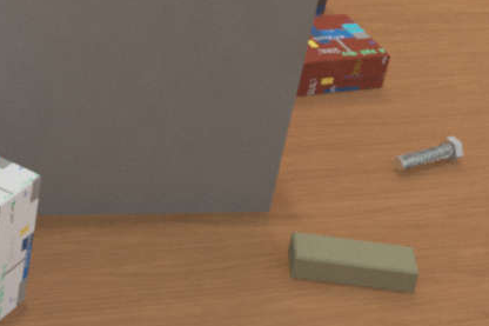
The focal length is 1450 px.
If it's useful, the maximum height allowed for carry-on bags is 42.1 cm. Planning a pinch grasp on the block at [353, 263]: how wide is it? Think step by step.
Distance from the camera: about 86.6 cm
Endpoints: (350, 283), (356, 240)
Size in the image = sqrt((356 - 350)^2 + (283 - 240)^2) = 43 px
True size = distance from the camera * size in the image / focal length = 86.6 * 43 / 1450 = 2.6 cm
